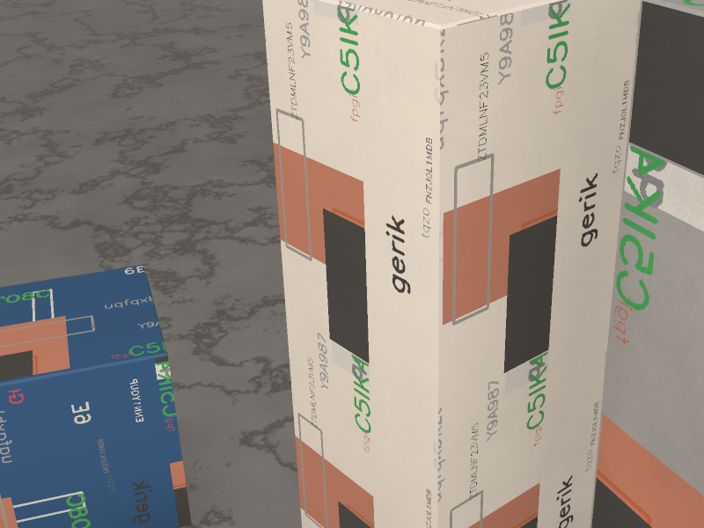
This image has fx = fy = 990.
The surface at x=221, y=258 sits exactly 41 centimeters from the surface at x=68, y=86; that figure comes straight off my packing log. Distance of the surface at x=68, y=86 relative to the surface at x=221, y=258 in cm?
41 centimeters.

